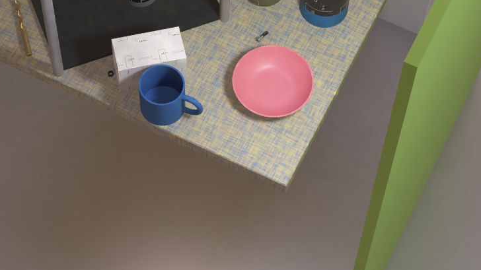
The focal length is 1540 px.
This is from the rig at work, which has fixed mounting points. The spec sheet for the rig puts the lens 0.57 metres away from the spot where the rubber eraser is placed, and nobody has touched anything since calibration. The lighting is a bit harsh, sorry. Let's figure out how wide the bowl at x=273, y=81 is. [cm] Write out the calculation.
Distance: about 266.7 cm
Opposite edges: (232, 81), (313, 81)
Apparent span = 313 - 232 = 81 px
Actual span = distance * apparent span / focal length = 266.7 * 81 / 1540 = 14.0 cm
